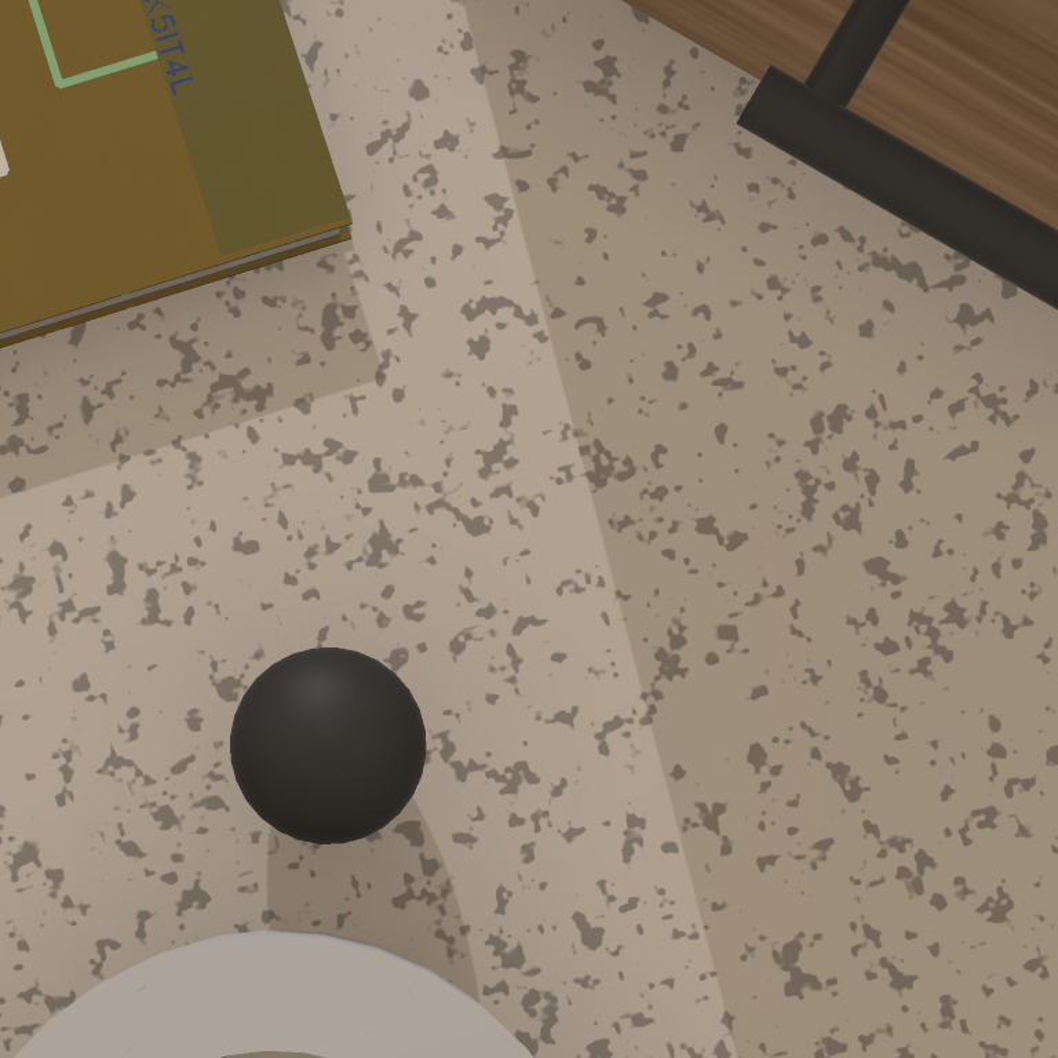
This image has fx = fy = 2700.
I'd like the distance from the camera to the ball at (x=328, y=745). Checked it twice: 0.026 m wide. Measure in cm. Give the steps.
Real size ≈ 2.6 cm (from the question)
Opposite edges: (230, 745), (424, 745)
Size in the image = 424 - 230 = 194 px
Depth = focal length * real size / size in the image = 2700 * 2.6 / 194 = 36.2 cm
